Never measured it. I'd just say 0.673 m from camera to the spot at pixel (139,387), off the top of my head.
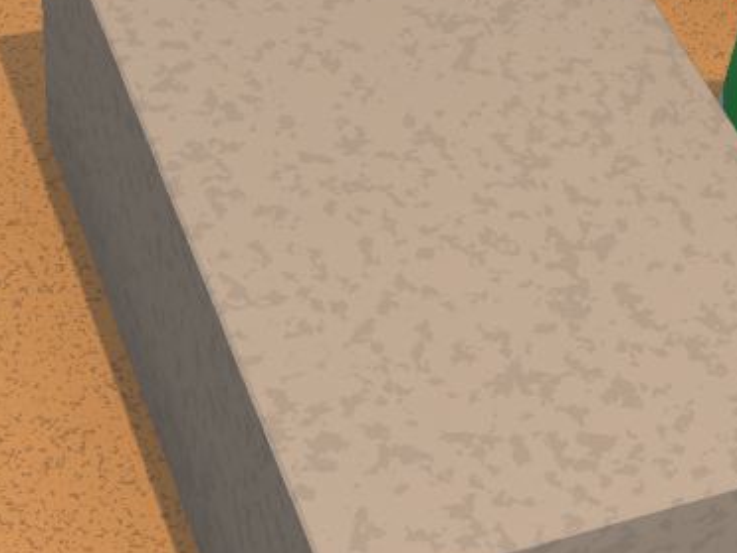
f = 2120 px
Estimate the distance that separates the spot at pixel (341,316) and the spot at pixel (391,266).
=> 0.016 m
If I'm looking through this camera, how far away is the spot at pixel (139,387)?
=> 0.497 m
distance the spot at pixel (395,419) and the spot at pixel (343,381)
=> 0.012 m
